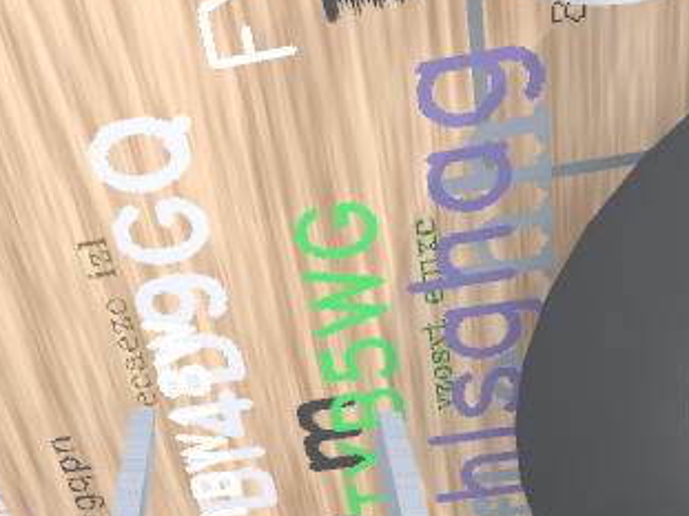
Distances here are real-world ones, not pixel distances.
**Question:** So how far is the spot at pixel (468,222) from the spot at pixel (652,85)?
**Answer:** Just about 5.3 cm.

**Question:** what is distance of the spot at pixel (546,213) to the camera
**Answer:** I'd say 20.5 cm.

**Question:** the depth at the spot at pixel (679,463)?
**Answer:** 24.4 cm from the camera.

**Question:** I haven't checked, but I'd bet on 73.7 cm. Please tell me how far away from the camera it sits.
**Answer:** Depth: 24.4 cm.

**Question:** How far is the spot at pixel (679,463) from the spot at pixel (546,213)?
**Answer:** 9.1 cm or so.

